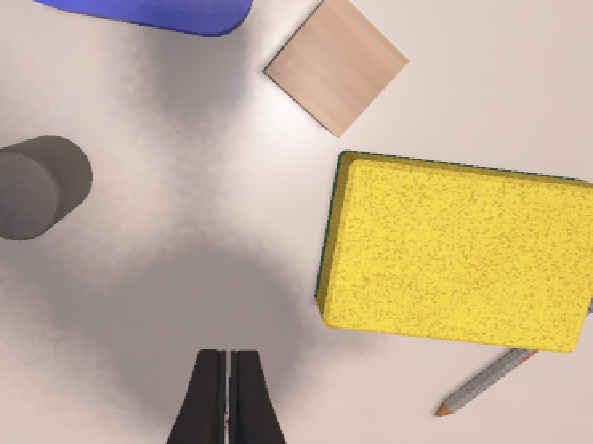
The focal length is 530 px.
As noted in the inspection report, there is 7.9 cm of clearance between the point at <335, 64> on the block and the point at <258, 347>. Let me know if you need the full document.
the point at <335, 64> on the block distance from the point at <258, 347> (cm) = 7.9
